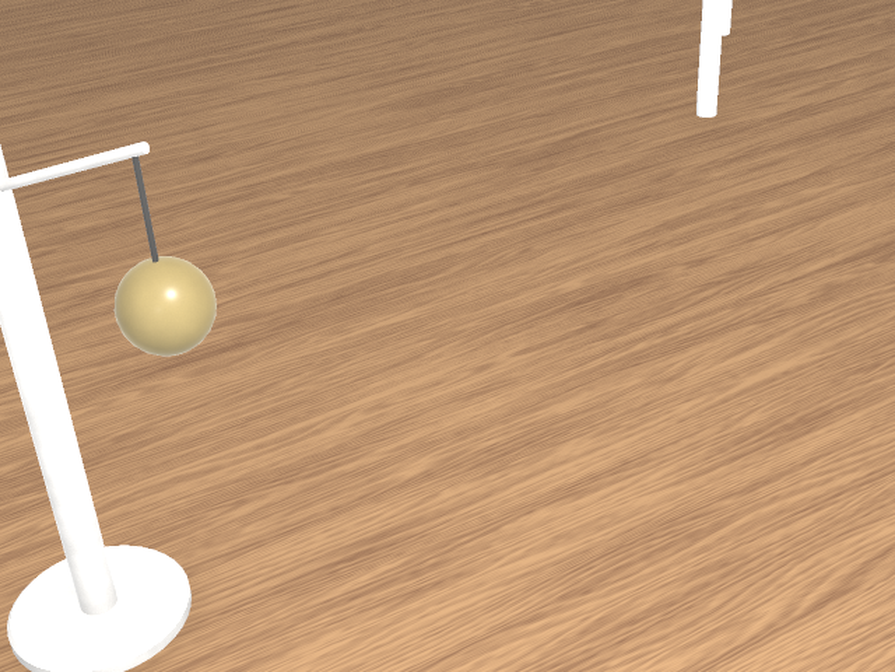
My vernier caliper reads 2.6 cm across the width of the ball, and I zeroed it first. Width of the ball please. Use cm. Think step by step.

Real span: about 2.6 cm (given)
There's nothing to calculate: the width is 2.6 cm.
